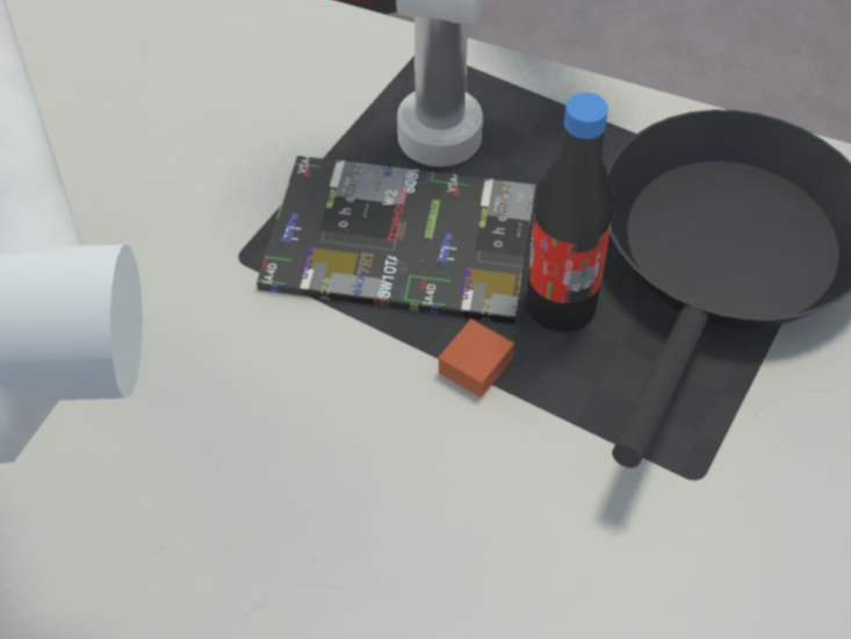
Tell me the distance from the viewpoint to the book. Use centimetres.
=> ~113.1 cm
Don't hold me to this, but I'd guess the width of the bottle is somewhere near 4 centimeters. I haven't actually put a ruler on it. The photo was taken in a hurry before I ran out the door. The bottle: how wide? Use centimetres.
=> ~5.8 cm
